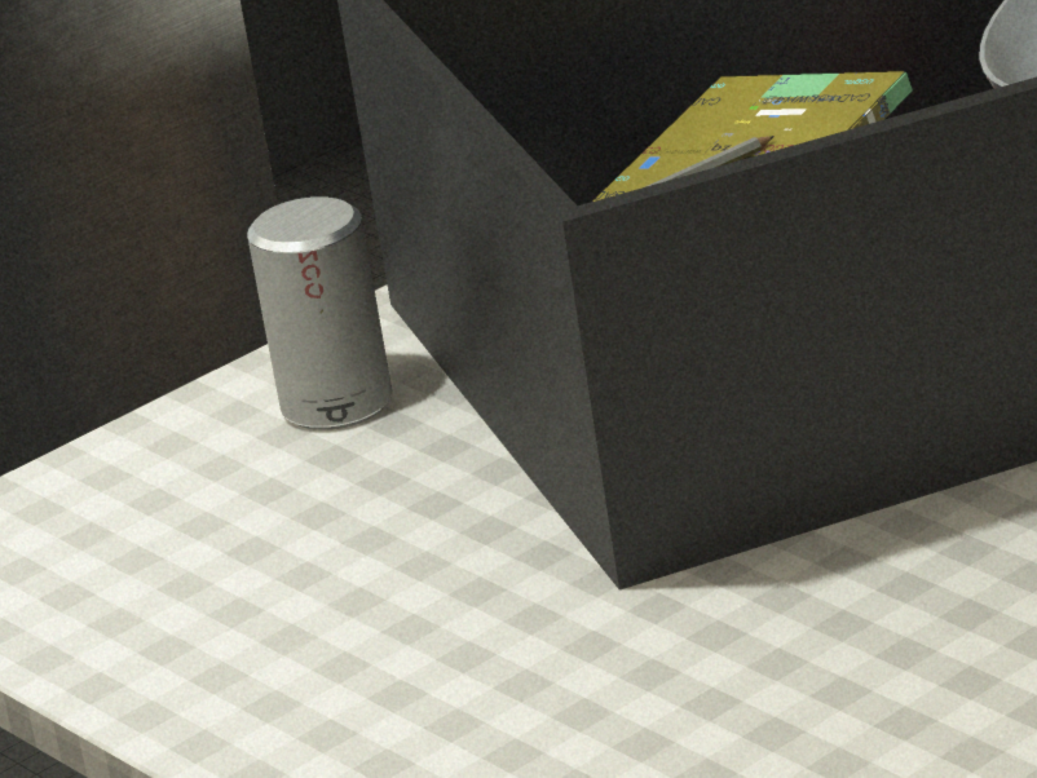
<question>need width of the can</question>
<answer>approximately 0.06 m</answer>
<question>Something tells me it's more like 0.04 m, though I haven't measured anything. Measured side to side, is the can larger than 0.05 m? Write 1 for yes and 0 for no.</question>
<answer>1</answer>
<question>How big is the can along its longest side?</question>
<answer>approximately 0.13 m</answer>
